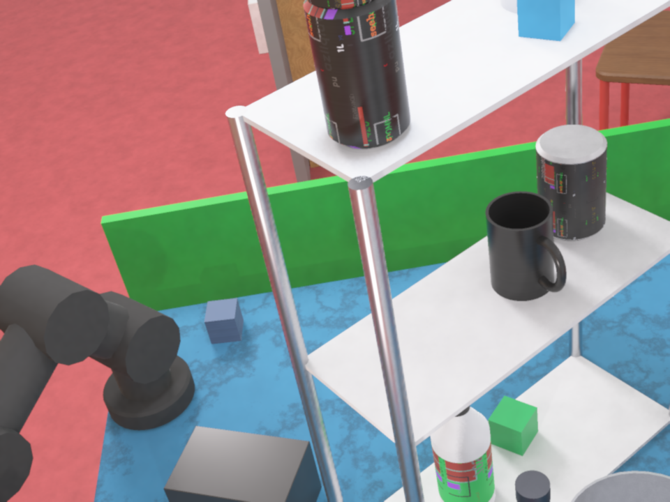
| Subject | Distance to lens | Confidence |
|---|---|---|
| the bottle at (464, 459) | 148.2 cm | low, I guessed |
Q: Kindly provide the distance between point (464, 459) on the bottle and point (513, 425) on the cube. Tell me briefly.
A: It's about 13.3 cm.
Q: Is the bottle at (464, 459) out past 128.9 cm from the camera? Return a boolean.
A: false
